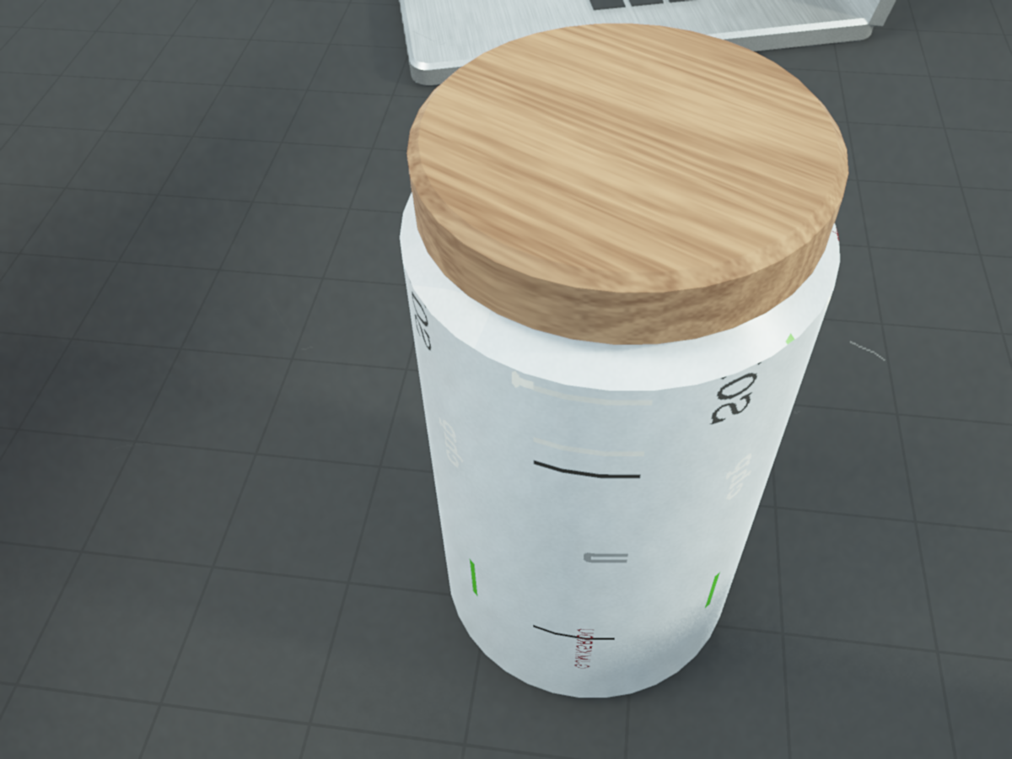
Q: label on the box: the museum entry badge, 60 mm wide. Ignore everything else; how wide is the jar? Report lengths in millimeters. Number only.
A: 69
